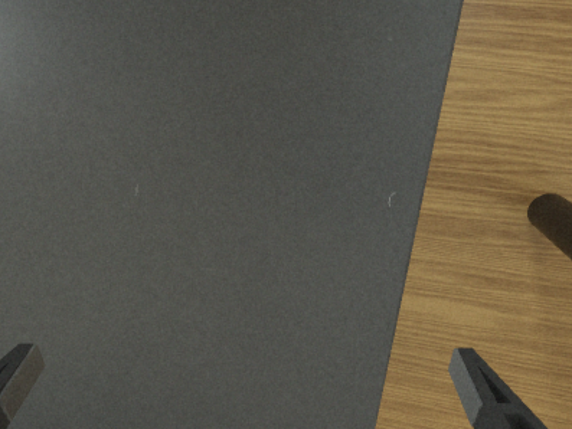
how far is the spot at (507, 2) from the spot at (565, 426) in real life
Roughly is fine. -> 113 cm
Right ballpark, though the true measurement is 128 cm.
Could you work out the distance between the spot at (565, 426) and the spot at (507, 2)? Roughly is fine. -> 128 cm
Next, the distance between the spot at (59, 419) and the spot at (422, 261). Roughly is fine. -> 109 cm
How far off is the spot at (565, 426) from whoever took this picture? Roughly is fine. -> 138 cm
